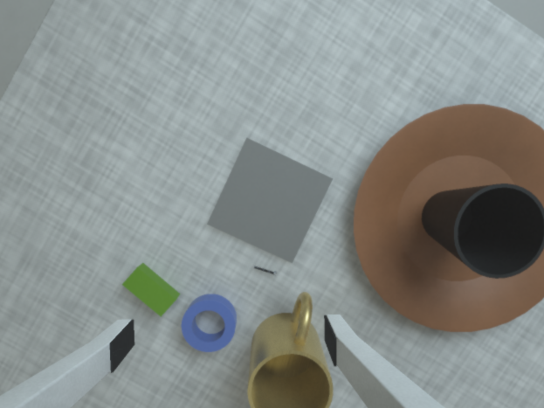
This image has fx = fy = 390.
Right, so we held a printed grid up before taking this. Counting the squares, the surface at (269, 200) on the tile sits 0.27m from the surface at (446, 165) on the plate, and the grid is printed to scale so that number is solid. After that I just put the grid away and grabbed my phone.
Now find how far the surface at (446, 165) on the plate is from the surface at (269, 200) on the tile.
0.27m
